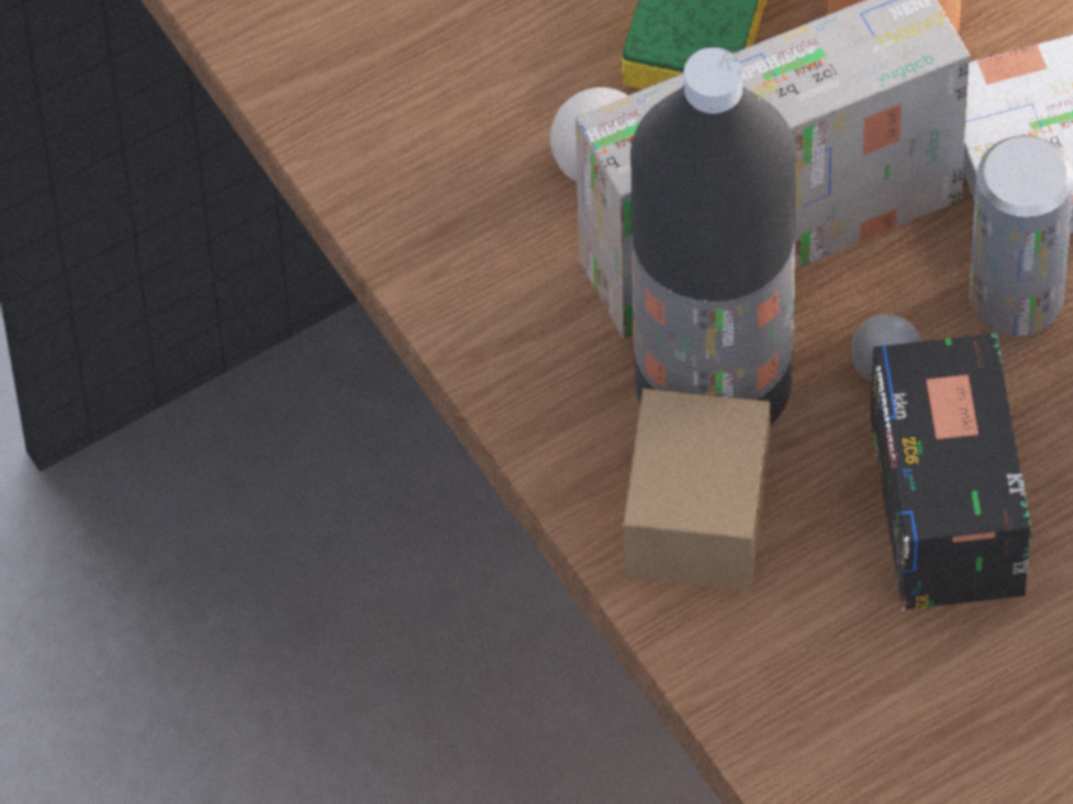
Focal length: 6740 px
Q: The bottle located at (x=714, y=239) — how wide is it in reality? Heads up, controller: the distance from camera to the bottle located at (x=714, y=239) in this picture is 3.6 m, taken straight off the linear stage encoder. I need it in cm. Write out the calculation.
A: Distance: about 360.0 cm (from the question)
Endpoints: (631, 237), (794, 237)
Span in the image = 794 - 631 = 163 px
Actual span = distance * span in the image / focal length = 360.0 * 163 / 6740 = 8.7 cm
